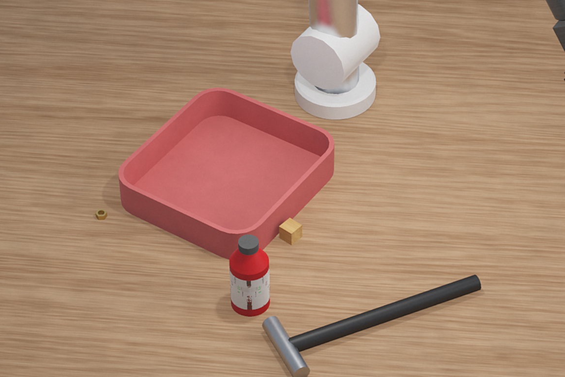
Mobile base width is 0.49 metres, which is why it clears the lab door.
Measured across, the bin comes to 0.3 metres.
